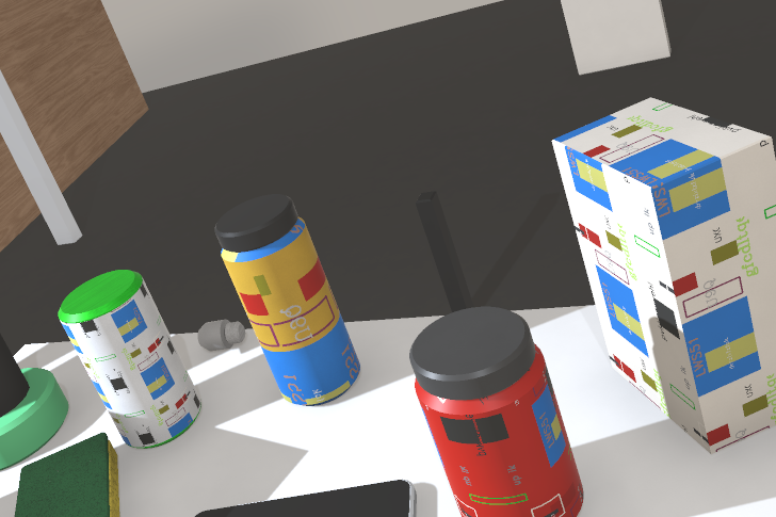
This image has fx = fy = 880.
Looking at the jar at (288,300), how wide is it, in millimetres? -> 59
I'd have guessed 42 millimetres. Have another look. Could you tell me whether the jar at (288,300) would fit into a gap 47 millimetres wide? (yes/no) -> no
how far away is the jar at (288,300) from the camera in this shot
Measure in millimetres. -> 588
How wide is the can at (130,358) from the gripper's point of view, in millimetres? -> 64
